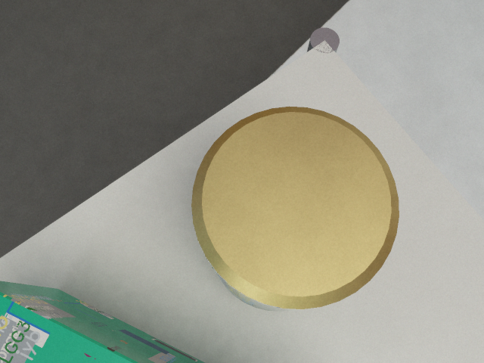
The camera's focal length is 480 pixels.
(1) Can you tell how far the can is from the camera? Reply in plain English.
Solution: Measured from the camera, the can is 165 millimeters away.
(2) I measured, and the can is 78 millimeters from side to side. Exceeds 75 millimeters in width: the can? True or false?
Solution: True.
